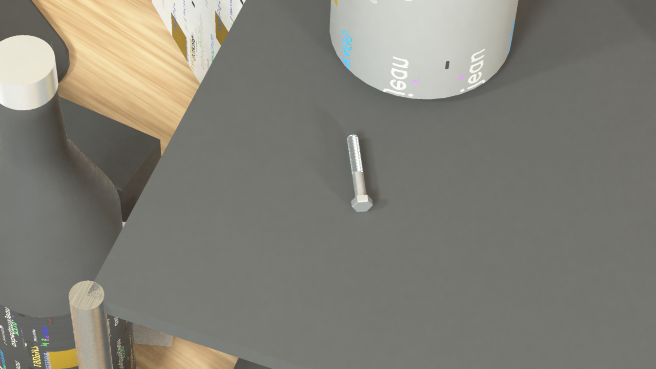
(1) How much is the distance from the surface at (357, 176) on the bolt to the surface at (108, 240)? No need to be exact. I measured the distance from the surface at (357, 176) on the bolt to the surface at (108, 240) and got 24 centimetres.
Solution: 24 centimetres
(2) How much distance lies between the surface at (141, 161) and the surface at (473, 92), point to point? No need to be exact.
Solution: 45 centimetres
